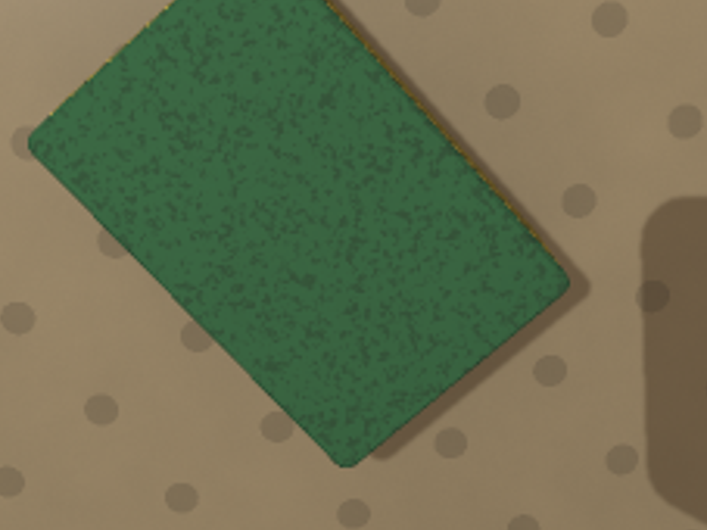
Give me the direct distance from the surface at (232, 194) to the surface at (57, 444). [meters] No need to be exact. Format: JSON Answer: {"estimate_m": 0.09}
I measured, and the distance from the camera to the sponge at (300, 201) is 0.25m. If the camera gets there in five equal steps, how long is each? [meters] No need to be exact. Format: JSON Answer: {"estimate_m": 0.05}
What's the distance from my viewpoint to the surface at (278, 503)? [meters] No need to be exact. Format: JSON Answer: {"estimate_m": 0.31}
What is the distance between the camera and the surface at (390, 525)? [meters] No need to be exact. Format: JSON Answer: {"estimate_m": 0.31}
